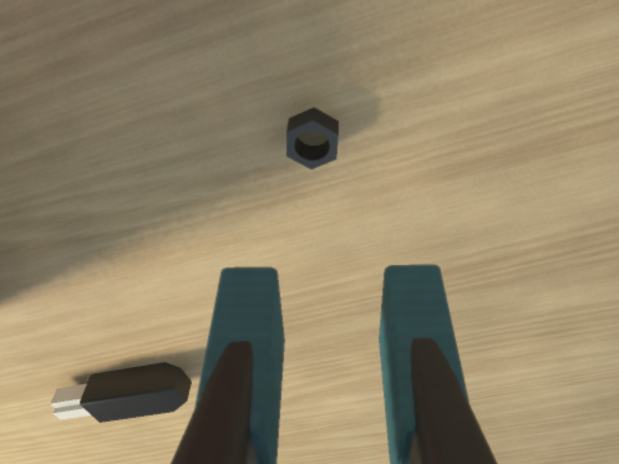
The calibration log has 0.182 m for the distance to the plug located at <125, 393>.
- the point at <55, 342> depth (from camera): 0.183 m
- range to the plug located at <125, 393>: 0.182 m
